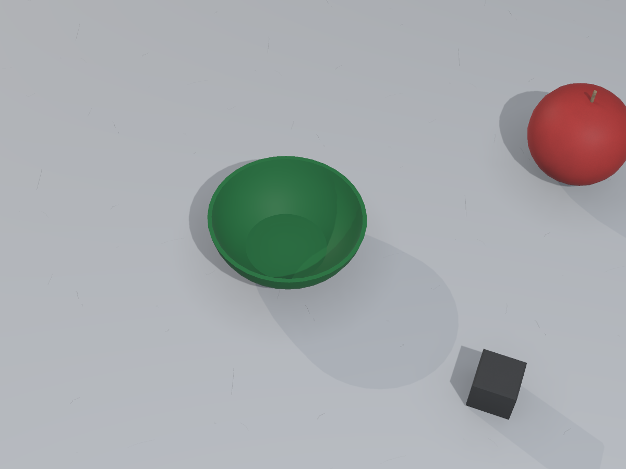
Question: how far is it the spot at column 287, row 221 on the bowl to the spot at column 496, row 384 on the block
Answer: 20.1 cm

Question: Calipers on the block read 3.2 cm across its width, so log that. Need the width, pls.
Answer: 3.2 cm

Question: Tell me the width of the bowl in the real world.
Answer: 12.1 cm

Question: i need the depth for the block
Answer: 75.7 cm

